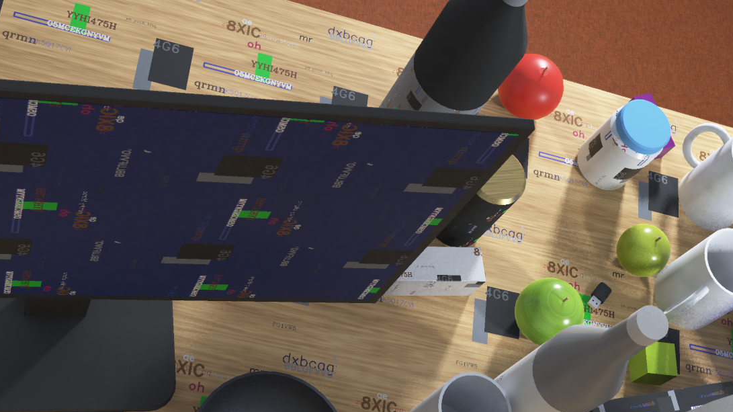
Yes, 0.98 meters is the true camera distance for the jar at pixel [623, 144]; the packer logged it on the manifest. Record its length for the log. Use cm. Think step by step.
Depth = 98.0 cm, as given
Opposite edges: (587, 180), (660, 109)
Span in the image = √((660 - 587)² + (180 - 109)²) = 102 px
Focal length ≈ 1200 px
Physical span = depth × span in the image / focal length = 98.0 × 102 / 1200 = 8.3 cm
